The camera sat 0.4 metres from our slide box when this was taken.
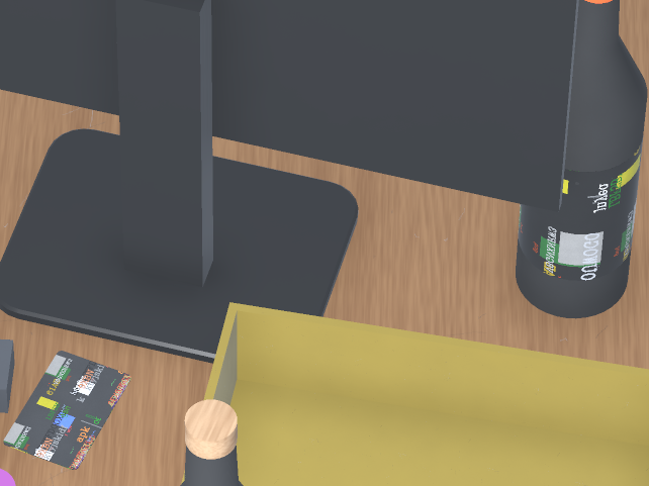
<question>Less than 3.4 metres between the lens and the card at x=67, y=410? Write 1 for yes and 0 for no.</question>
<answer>1</answer>
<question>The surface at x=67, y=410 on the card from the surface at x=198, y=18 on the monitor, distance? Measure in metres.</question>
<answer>about 0.3 metres</answer>
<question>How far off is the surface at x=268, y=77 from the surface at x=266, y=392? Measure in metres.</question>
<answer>about 0.2 metres</answer>
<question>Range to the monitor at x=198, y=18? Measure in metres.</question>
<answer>about 2.8 metres</answer>
